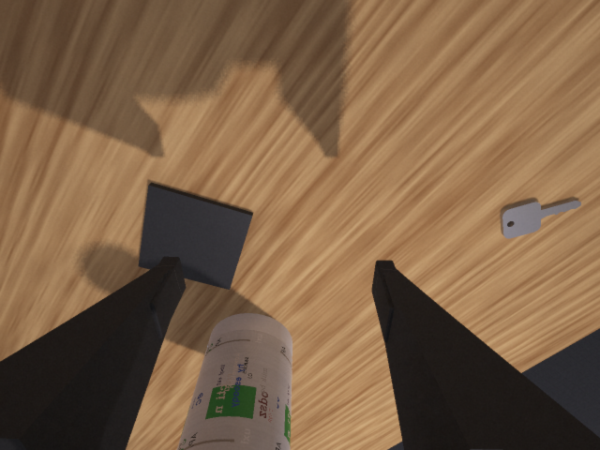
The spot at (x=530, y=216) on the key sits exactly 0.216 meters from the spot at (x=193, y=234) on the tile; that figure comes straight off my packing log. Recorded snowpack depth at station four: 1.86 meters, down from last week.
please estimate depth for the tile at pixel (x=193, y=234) 0.22 meters
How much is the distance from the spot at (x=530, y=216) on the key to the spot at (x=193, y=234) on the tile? 0.216 meters
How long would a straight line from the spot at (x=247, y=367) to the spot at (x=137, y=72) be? 0.185 meters
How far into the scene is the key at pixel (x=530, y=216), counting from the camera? 0.214 meters
